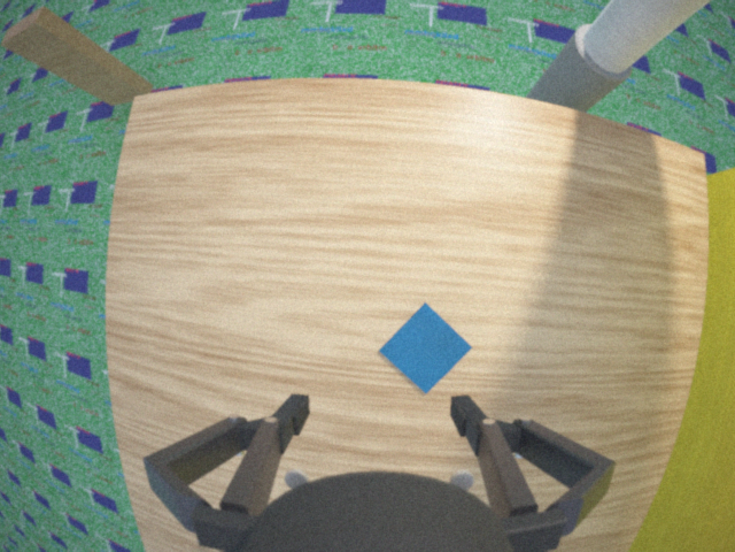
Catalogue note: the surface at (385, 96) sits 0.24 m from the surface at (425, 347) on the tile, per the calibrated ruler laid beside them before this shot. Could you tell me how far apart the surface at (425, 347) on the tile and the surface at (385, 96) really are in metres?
0.24

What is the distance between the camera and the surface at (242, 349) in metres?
0.325

